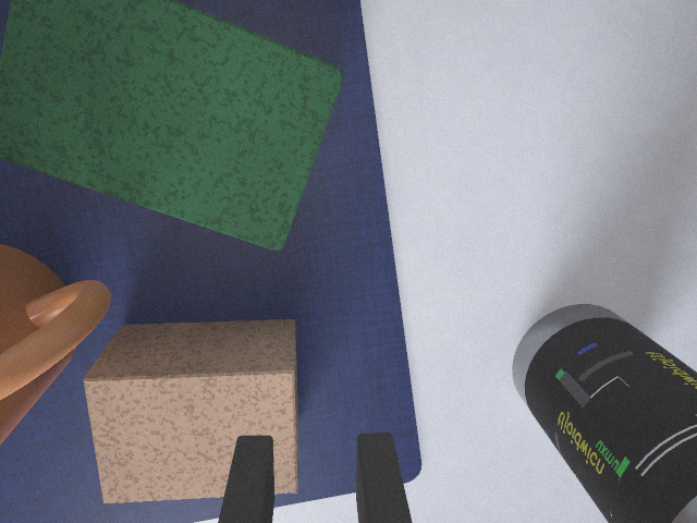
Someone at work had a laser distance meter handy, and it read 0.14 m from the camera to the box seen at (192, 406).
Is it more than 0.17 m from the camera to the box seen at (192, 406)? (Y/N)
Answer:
N
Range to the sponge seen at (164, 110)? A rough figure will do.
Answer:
0.13 m from the camera.
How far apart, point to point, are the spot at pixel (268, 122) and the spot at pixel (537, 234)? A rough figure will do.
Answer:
I get 0.09 m.
